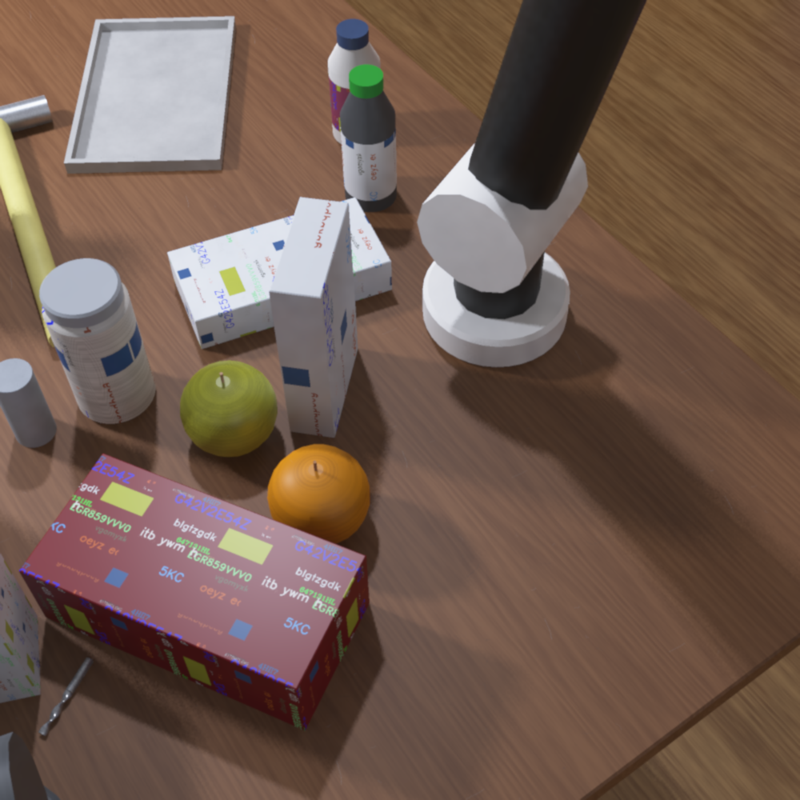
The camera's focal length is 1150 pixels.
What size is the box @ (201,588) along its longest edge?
0.223 m

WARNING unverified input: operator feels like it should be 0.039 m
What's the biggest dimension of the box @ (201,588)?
0.223 m

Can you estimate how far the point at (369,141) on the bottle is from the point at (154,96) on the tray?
0.297 m

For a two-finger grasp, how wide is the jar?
0.063 m

